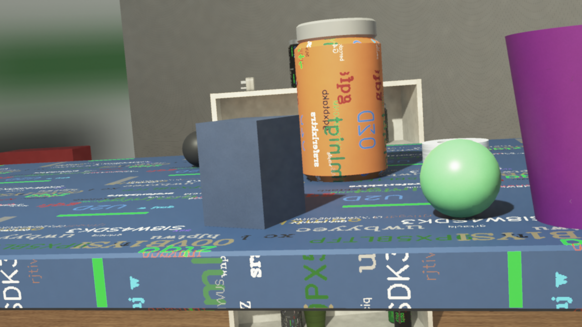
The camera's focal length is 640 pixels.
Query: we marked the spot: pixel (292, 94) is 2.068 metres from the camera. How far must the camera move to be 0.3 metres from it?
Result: 1.768 metres
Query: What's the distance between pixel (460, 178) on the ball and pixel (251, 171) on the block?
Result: 0.112 metres
